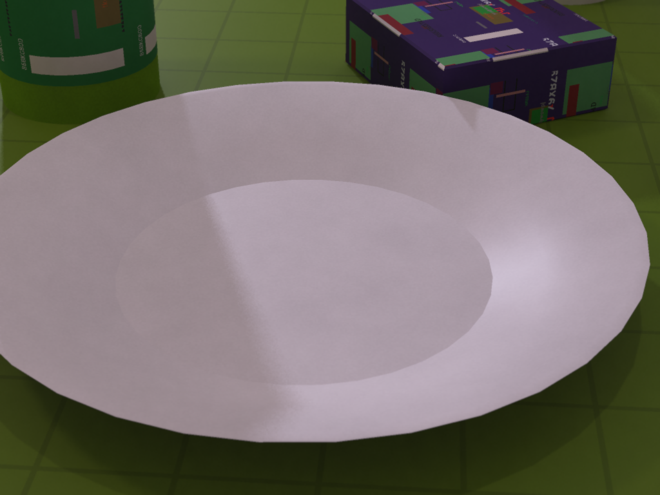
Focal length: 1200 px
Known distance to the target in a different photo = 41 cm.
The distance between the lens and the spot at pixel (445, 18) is 44.7 cm.
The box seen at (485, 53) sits 41.8 cm from the camera.
